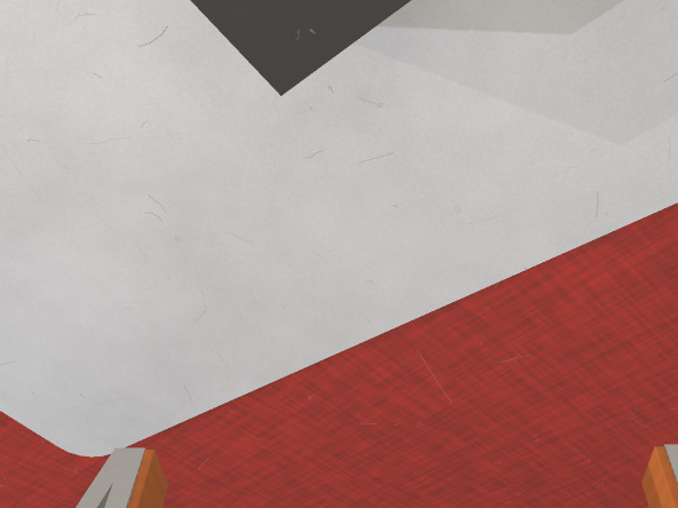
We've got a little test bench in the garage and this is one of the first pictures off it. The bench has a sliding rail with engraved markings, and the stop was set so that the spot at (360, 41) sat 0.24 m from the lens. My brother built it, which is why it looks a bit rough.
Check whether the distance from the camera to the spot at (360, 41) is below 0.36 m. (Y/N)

Y

